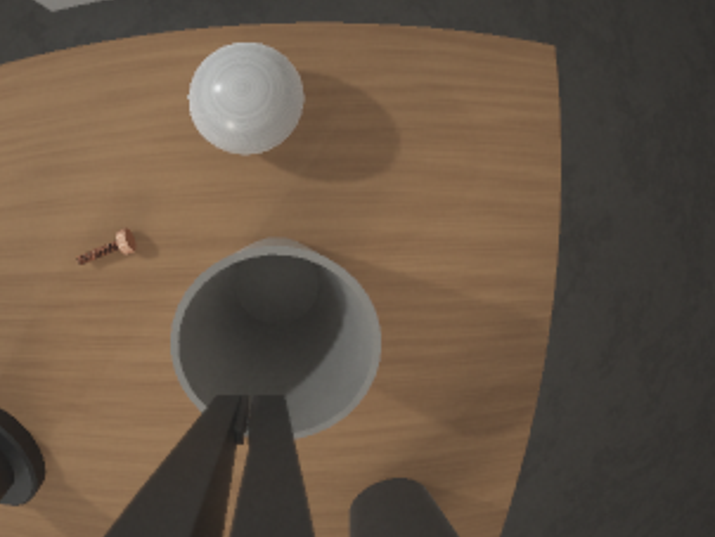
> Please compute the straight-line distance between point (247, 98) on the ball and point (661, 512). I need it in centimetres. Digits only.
228.5
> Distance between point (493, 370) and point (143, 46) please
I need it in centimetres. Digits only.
30.2
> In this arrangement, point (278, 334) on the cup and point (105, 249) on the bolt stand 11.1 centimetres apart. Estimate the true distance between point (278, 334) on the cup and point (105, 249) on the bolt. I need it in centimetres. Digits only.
11.1
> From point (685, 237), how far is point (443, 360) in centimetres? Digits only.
134.7
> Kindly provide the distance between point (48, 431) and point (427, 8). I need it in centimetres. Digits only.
104.2
